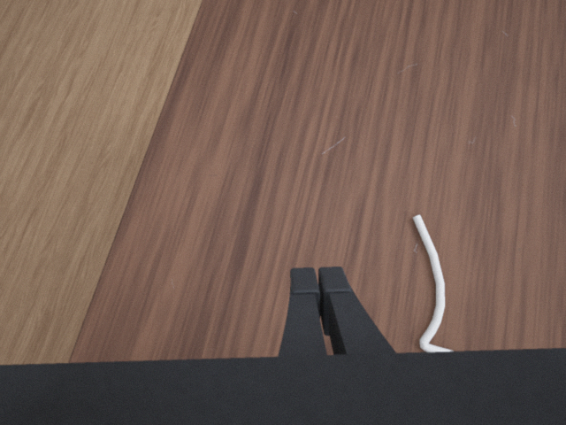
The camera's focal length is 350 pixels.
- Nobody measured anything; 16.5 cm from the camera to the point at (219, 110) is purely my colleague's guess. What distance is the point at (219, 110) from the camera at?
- 25.2 cm
